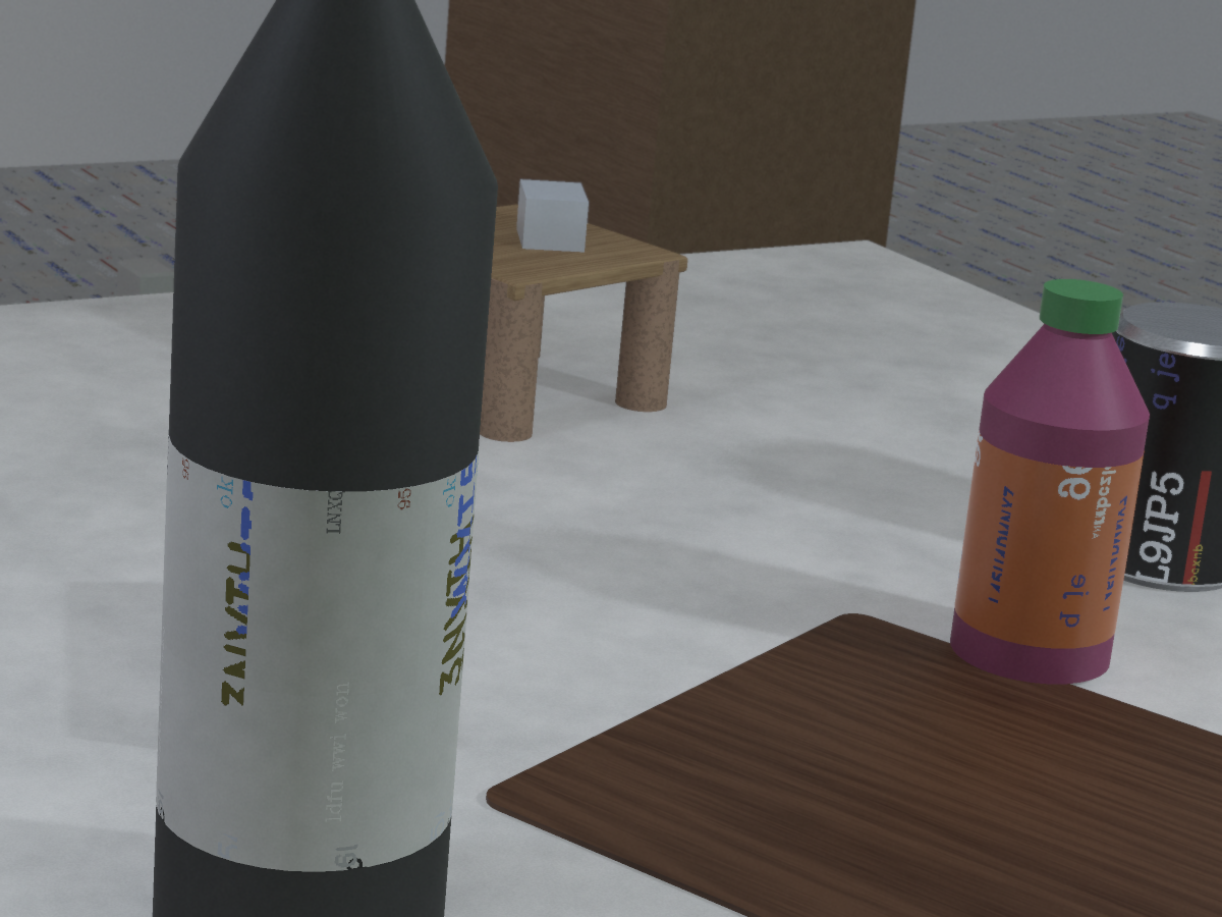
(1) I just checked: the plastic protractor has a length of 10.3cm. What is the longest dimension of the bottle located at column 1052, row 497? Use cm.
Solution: 15.6cm
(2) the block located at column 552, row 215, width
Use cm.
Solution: 3.3cm
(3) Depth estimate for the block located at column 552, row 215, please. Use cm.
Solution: 128.6cm
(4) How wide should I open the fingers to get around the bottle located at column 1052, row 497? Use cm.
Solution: 6.2cm
